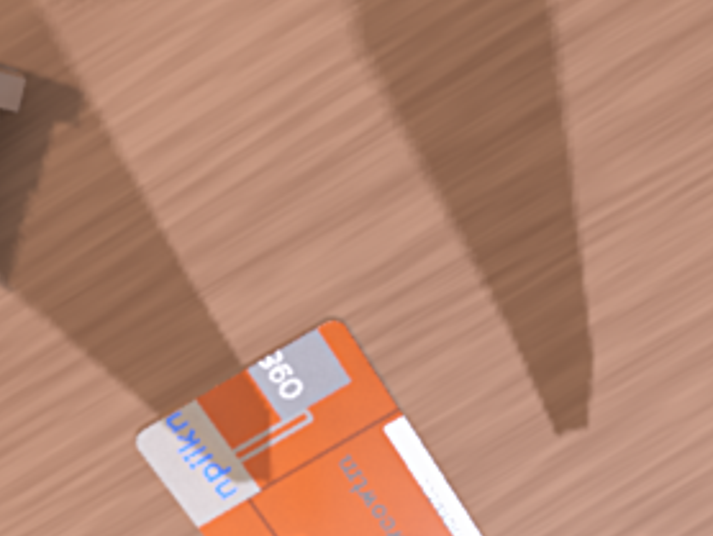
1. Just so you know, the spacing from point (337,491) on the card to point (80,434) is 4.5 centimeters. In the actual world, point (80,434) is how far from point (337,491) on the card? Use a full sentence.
The distance from point (337,491) on the card to point (80,434) is 4.5 centimeters.
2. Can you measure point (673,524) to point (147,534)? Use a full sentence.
The segment joining point (673,524) and point (147,534) has a length of 9.7 centimeters.
